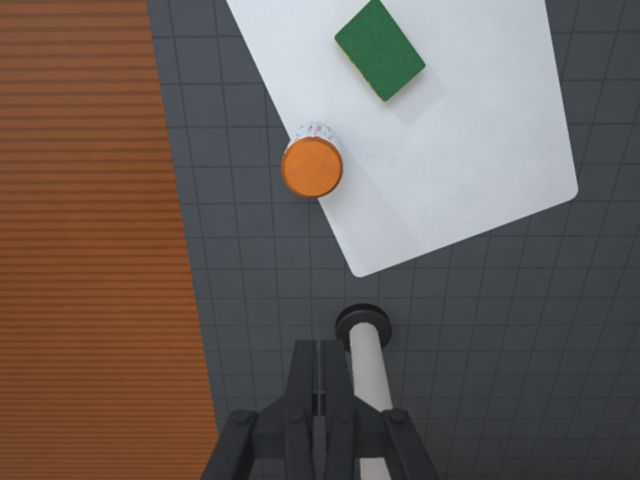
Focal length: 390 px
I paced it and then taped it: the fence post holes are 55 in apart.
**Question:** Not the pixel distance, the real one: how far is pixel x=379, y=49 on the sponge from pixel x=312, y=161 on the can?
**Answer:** About 6.2 in.

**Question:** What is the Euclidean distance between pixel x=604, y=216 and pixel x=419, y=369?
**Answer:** About 14.5 in.

